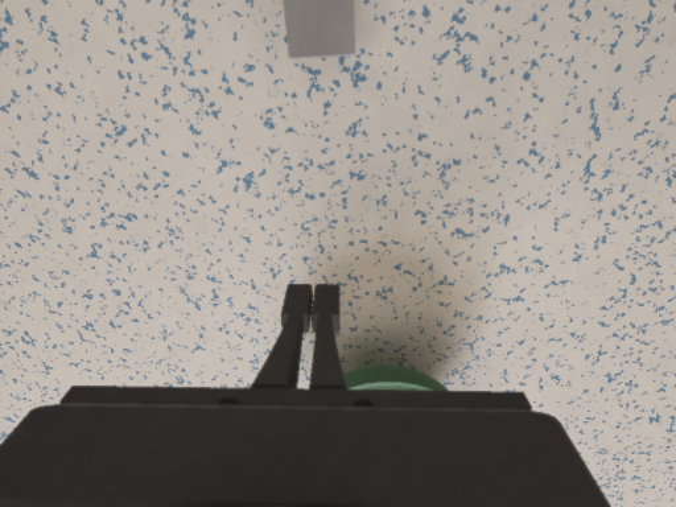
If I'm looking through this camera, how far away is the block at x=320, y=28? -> 0.142 m
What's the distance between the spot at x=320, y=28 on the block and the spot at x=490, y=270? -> 0.153 m
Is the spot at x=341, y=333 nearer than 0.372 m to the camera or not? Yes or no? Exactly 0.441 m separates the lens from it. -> no
